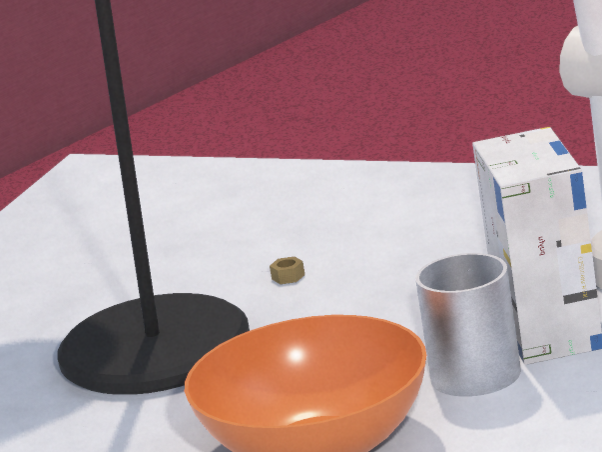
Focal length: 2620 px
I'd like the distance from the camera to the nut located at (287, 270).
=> That's 2.27 metres.
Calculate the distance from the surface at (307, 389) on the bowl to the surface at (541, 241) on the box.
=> That's roughly 0.21 metres.
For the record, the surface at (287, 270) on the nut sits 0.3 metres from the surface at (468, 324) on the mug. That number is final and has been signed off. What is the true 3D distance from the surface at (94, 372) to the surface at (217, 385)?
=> 0.15 metres
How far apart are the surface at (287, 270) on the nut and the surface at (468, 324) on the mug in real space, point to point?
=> I get 0.3 metres.
